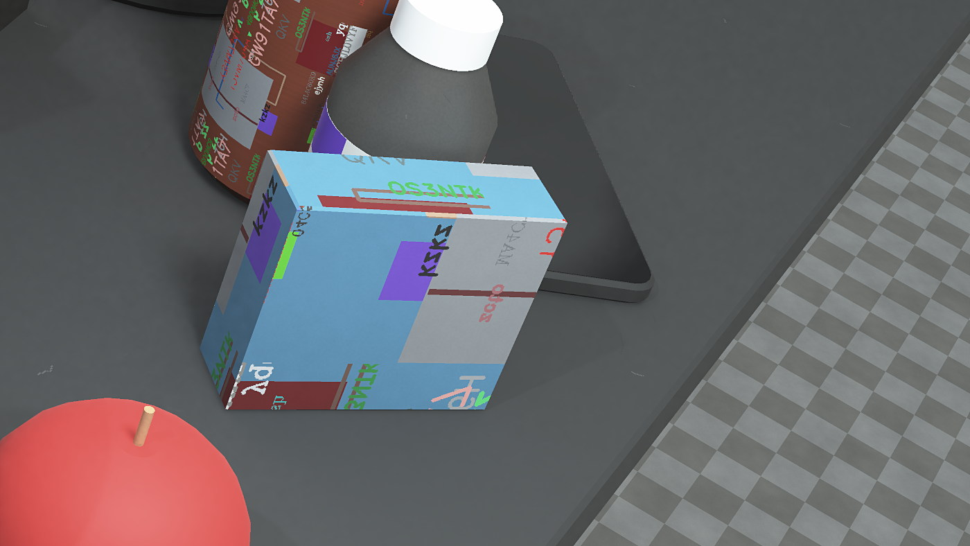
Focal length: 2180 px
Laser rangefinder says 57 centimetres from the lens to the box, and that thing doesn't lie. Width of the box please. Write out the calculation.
Depth ≈ 57.0 cm (given)
Opposite edges: (224, 278), (533, 297)
Size in pixels = √((533 - 224)² + (297 - 278)²) = 310 px
Real size = depth × size in pixels / focal length = 57.0 × 310 / 2180 = 8.1 cm
